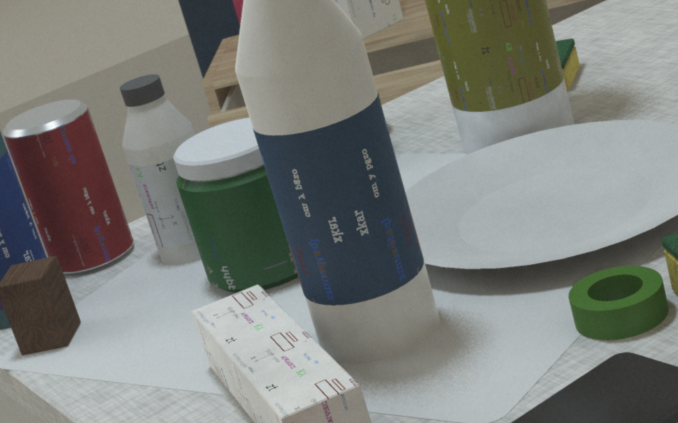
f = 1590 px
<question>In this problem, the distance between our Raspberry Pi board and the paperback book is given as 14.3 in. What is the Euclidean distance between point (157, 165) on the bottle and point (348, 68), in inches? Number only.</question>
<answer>11.5</answer>
